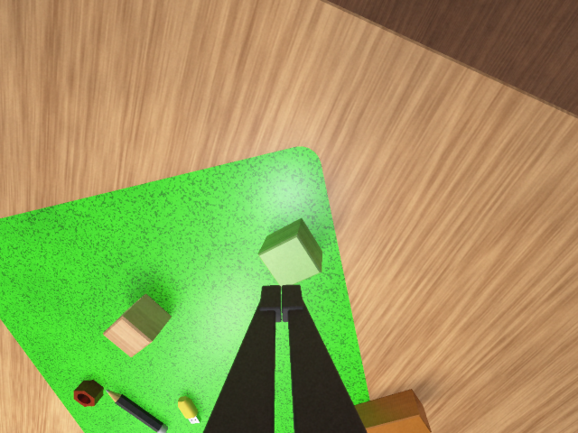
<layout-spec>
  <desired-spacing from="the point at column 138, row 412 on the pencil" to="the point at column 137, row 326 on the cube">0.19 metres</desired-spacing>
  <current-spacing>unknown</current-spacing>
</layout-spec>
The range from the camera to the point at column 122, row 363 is 0.294 metres.
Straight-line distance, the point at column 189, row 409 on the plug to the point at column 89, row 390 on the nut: 0.119 metres.
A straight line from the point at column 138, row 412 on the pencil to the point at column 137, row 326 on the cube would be 0.167 metres long.
